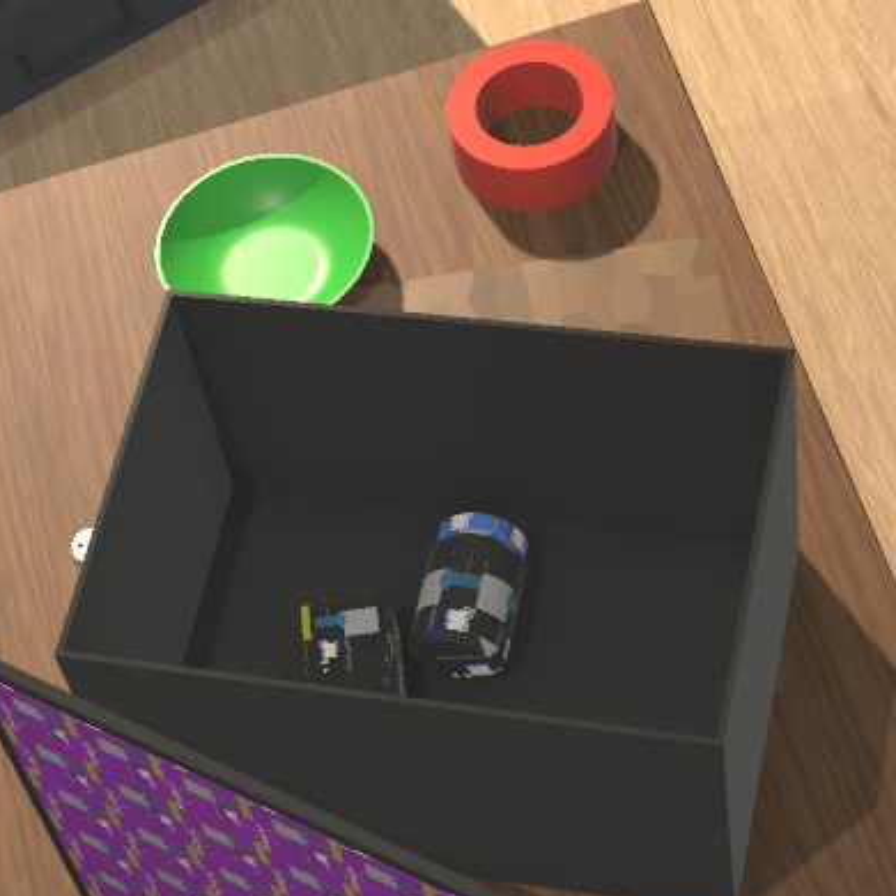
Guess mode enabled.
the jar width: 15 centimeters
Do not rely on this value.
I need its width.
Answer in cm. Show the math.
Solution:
Distance ≈ 181.2 cm
Edges: (424, 585), (516, 607)
Size in the image = √((516 - 424)² + (607 - 585)²) = 95 px
Focal length ≈ 2890 px
Real size = distance × size in the image / focal length = 181.2 × 95 / 2890 = 6.0 cm
